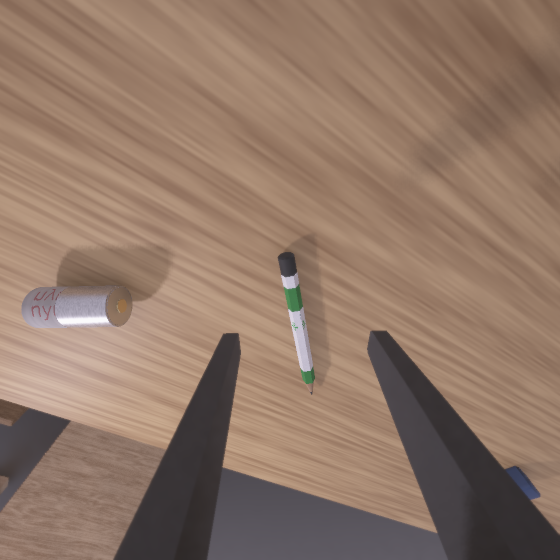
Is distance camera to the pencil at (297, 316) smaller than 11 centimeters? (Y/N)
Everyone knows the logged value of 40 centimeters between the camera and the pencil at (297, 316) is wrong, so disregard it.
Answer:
N.
